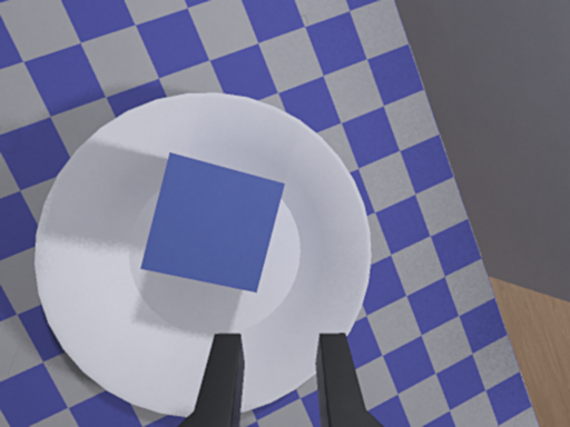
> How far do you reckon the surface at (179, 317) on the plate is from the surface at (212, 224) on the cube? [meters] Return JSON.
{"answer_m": 0.089}
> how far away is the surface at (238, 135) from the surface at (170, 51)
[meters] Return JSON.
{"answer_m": 0.067}
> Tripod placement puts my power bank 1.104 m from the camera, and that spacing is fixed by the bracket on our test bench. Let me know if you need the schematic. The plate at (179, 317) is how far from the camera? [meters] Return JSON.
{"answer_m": 0.206}
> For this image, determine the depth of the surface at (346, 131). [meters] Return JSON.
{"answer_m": 0.221}
